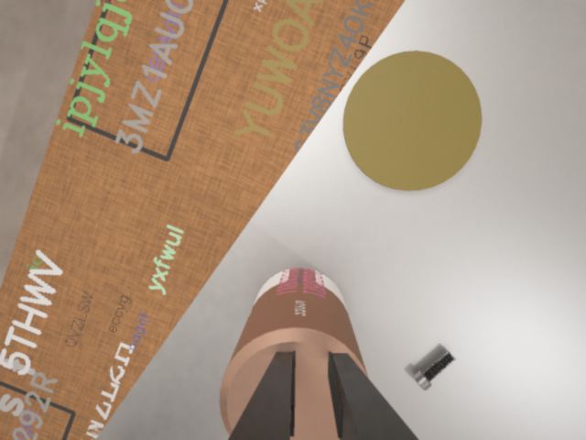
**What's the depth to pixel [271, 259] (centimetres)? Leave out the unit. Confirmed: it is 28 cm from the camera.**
28

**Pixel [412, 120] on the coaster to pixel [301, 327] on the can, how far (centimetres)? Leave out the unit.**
17

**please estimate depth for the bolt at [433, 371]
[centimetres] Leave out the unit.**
27.6

